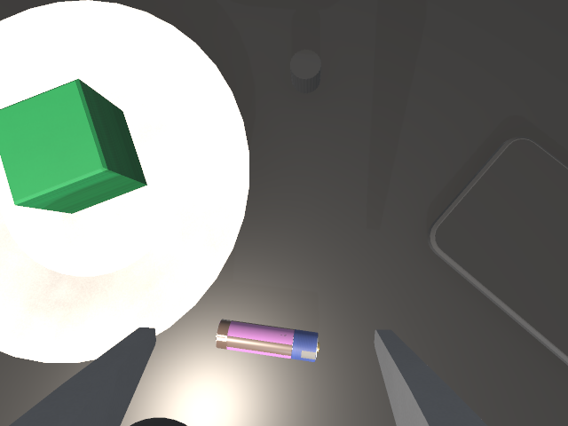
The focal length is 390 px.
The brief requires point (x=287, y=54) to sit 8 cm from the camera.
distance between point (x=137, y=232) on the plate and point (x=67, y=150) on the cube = 6 cm
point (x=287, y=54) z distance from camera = 22 cm
